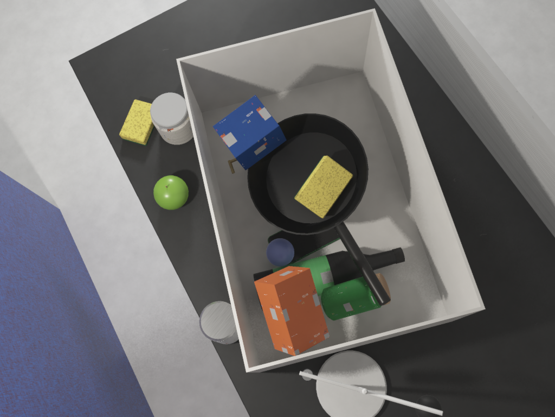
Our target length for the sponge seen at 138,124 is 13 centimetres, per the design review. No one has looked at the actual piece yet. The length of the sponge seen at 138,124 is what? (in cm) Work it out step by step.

Depth ≈ 122.3 cm
Opposite edges: (132, 141), (148, 103)
Apparent size = √((148 - 132)² + (141 - 103)²) = 41 px
Focal length ≈ 530 px
Real size = depth · apparent size / focal length = 122.3 · 41 / 530 = 9.5 cm
